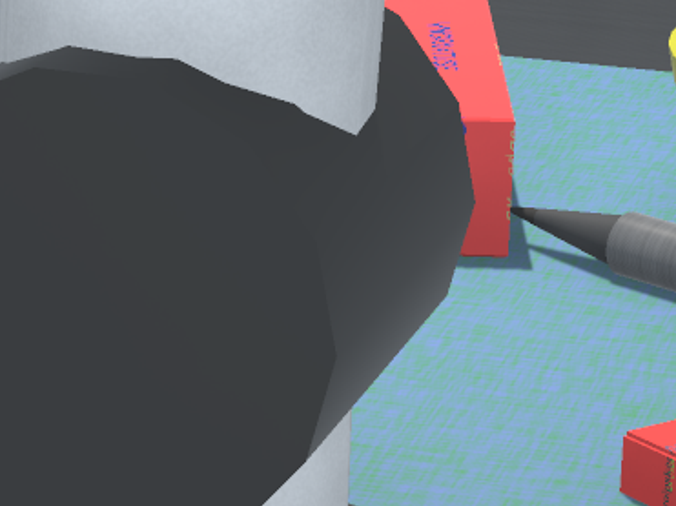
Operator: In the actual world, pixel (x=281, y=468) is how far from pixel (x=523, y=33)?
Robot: Approximately 80.8 cm
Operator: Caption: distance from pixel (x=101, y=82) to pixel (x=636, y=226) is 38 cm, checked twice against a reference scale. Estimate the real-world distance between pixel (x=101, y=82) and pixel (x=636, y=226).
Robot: 38 cm
